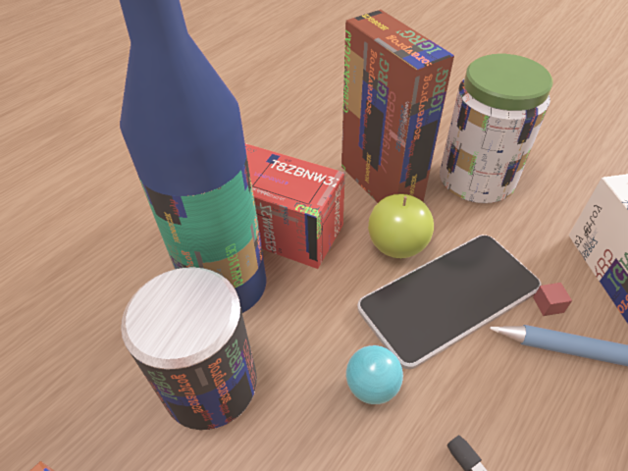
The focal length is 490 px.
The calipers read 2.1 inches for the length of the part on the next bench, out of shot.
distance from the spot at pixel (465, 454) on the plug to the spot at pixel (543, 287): 6.5 inches.
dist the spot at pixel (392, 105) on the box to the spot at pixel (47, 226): 14.5 inches.
